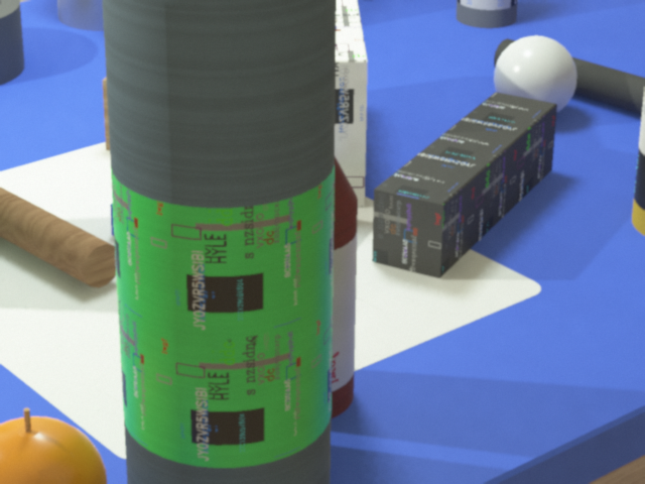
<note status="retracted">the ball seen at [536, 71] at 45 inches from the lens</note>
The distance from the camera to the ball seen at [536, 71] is 42.3 inches.
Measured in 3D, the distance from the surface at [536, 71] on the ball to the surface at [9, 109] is 13.9 inches.
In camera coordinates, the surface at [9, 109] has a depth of 44 inches.
